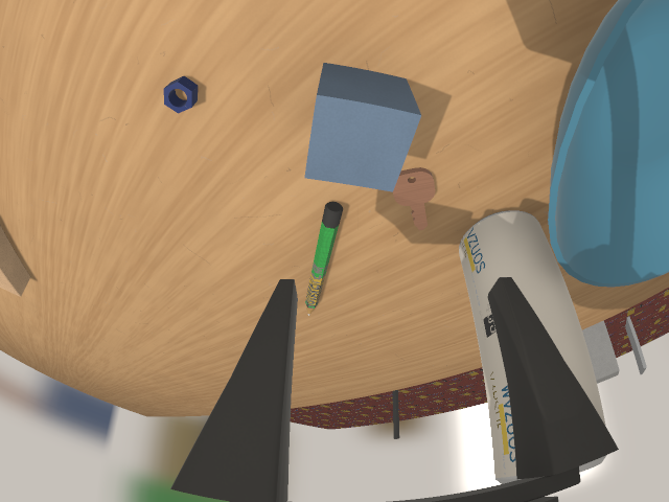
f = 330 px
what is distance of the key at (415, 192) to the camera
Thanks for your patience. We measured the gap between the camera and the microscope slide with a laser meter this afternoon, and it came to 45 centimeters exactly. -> It's 15.1 centimeters away.
